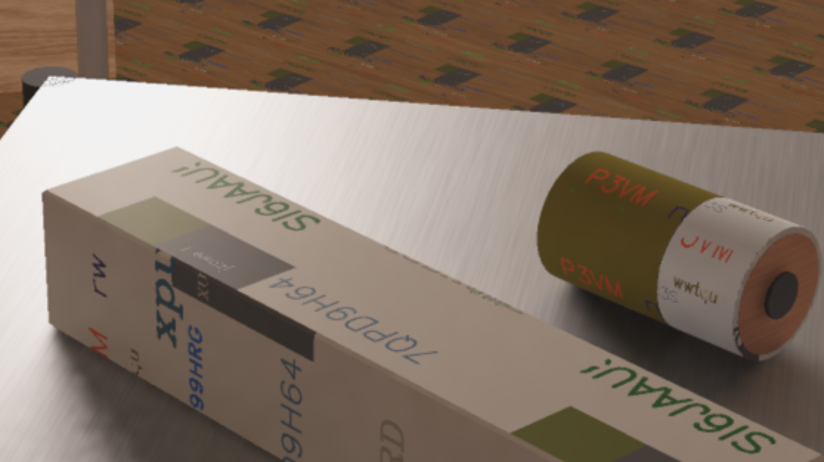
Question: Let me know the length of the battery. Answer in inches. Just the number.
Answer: 2.7

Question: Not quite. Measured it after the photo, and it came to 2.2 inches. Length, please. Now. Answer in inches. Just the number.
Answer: 2.2

